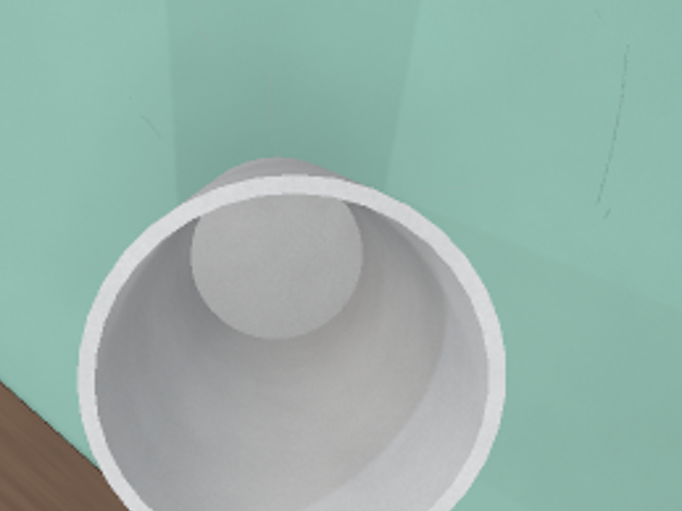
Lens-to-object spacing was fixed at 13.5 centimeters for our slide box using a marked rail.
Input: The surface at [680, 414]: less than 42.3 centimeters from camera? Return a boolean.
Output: true
